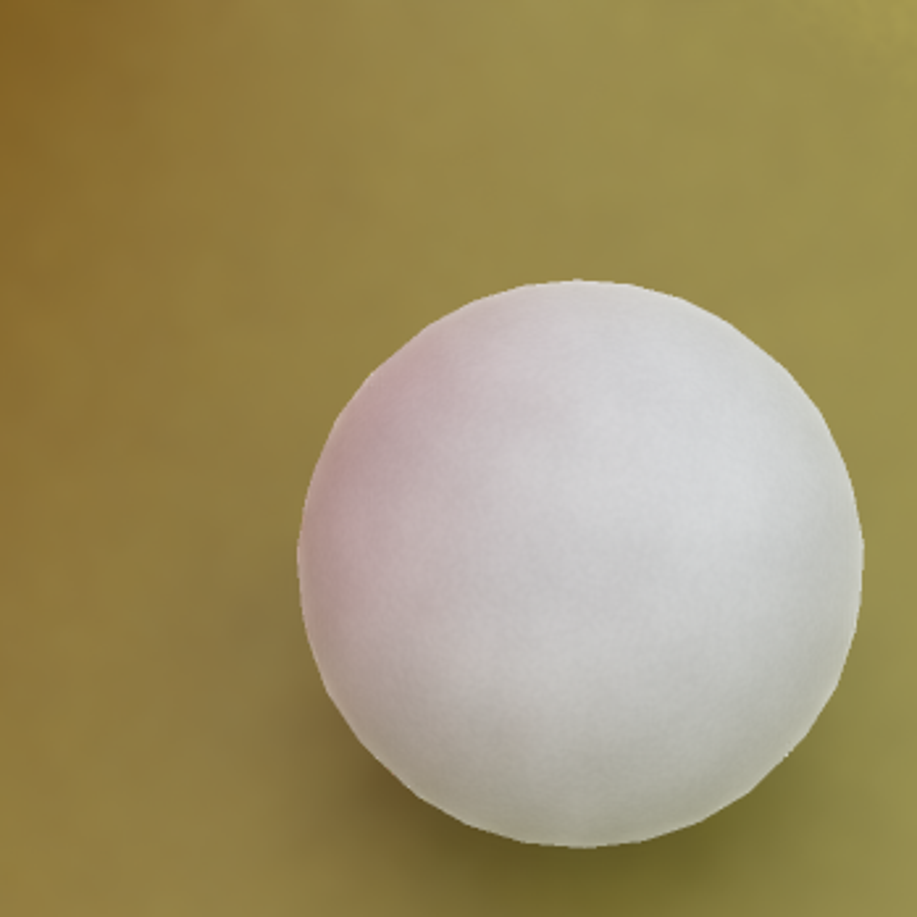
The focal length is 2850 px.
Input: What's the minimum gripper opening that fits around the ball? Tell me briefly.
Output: Roughly 6.6 cm.
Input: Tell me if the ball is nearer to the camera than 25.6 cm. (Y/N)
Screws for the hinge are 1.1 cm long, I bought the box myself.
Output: N
